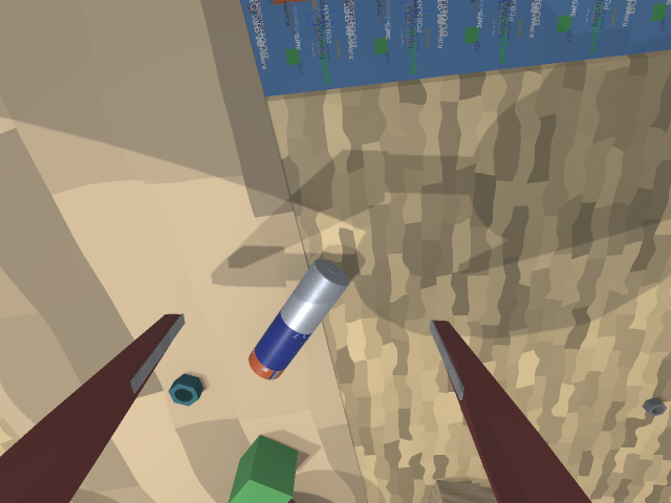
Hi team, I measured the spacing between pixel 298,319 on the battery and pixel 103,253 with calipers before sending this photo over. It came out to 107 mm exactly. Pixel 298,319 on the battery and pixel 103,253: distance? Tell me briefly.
I'll go with the given 107 mm.
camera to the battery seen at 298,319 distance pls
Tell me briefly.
165 mm from the camera.
